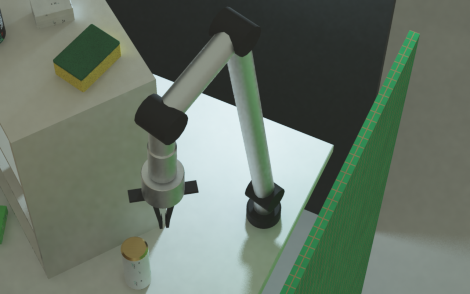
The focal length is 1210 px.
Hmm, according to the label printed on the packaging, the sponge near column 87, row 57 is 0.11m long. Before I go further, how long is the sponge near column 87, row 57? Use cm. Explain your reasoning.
True span = 11.0 cm, as given
Answer: 11.0 cm
